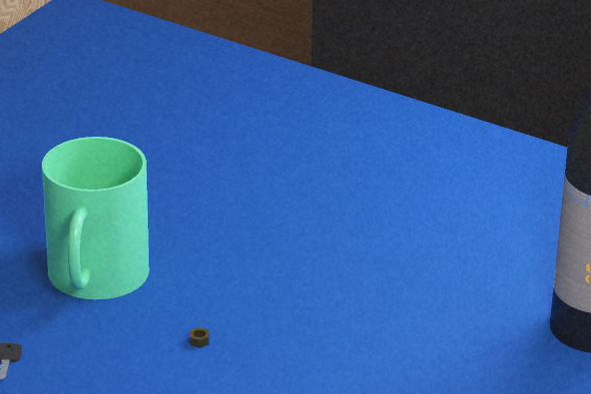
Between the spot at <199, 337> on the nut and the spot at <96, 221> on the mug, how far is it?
0.4 ft
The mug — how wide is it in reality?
0.3 ft
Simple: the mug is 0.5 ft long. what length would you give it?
0.5 ft
